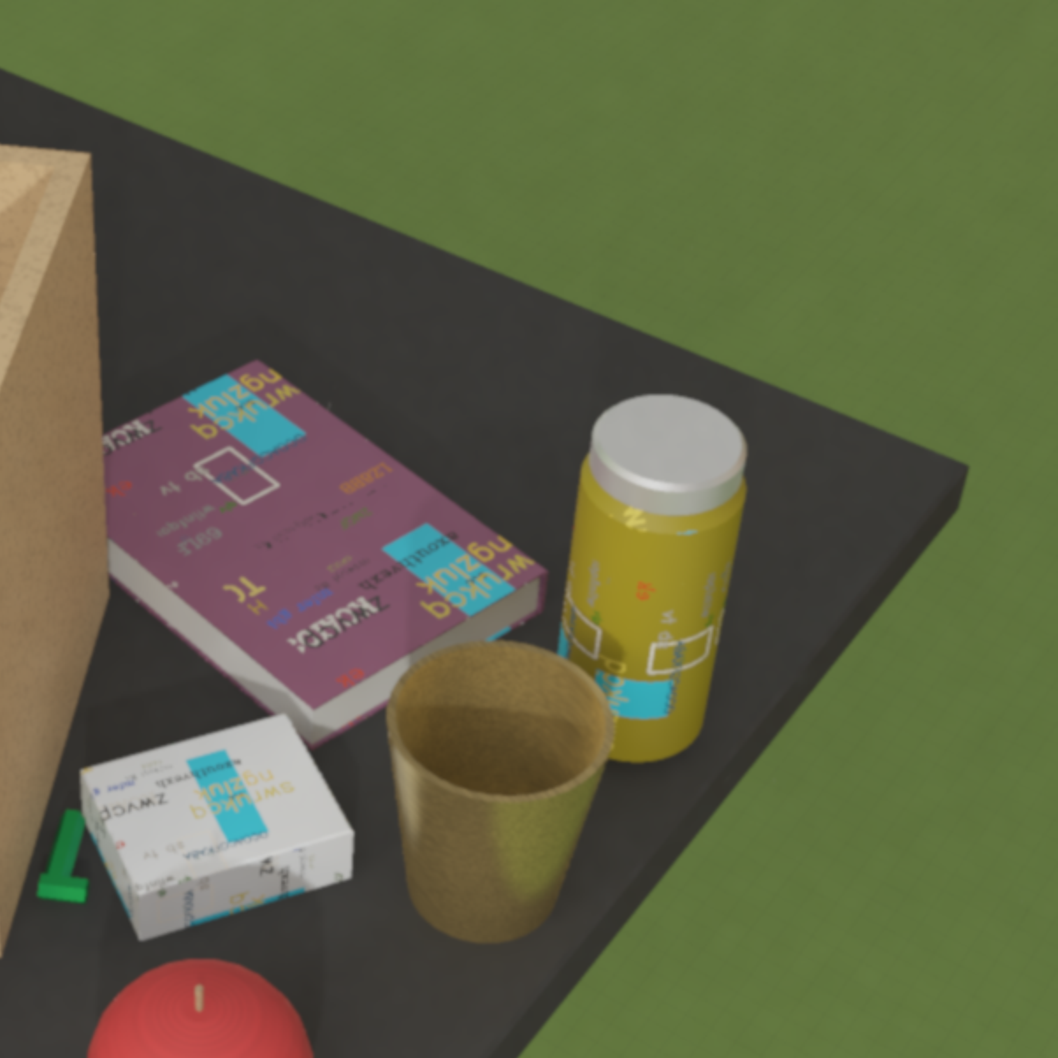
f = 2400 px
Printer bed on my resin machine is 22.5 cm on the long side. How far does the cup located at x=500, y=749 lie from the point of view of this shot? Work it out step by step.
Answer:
True span ≈ 7.3 cm
Edges: (397, 803), (599, 777)
Apparent span = sqrt((599 - 397)^2 + (803 - 777)^2) = 204 px
Distance from the camera = focal length * true span / apparent span = 2400 * 7.3 / 204 = 85.9 cm
